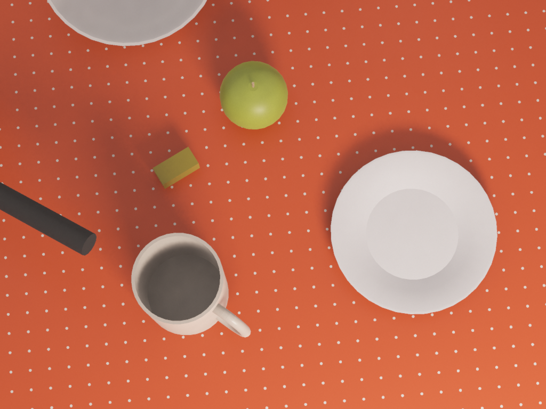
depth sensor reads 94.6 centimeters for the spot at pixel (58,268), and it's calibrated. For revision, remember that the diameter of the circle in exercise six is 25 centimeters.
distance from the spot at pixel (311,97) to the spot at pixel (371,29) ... 7.7 centimeters
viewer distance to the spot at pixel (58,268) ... 94.6 centimeters
